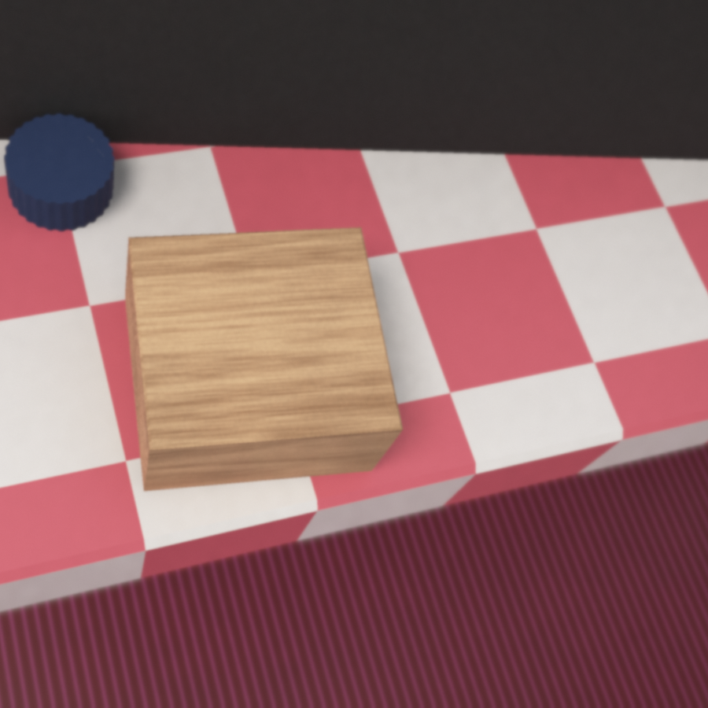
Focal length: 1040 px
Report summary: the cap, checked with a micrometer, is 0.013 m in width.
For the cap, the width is 0.013 m.
